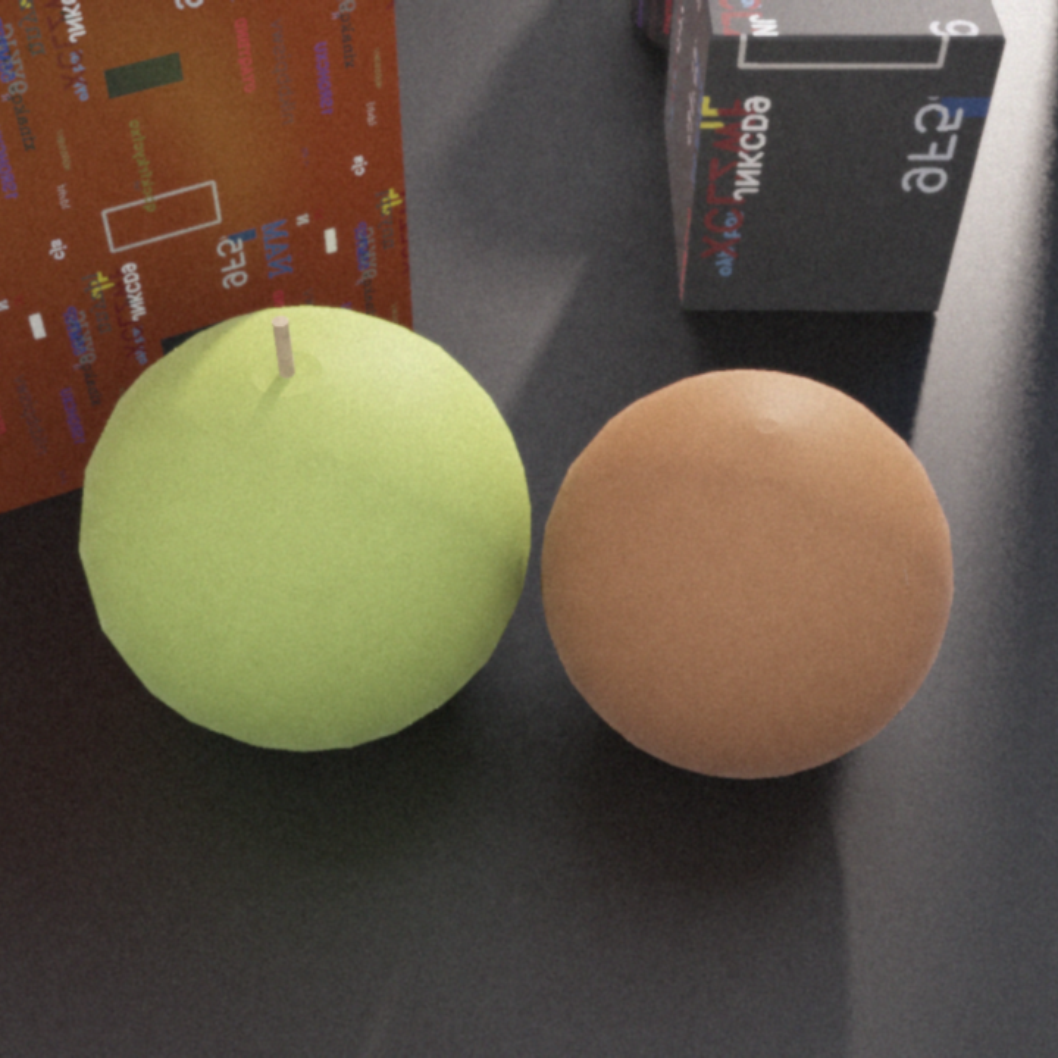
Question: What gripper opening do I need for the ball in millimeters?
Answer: approx. 63 mm

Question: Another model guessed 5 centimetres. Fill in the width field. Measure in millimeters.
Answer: approx. 63 mm

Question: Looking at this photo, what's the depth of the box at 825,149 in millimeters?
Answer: approx. 326 mm

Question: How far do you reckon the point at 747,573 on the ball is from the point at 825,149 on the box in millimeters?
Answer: approx. 135 mm

